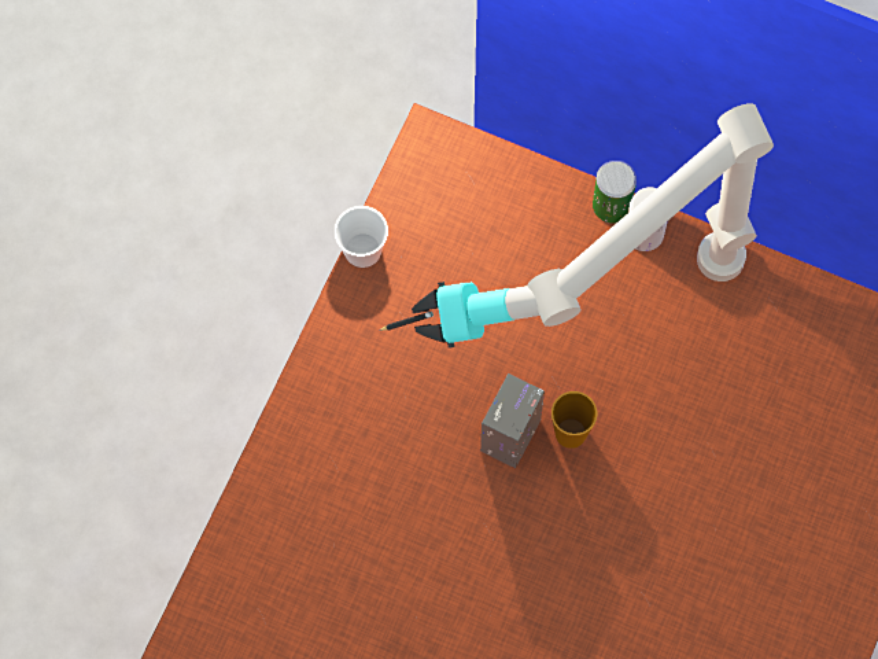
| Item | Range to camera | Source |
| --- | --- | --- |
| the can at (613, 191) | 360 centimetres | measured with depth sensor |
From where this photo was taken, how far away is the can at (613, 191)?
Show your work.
Depth ≈ 360.0 cm, as given
No estimate is needed, so the answer is 360.0 cm.
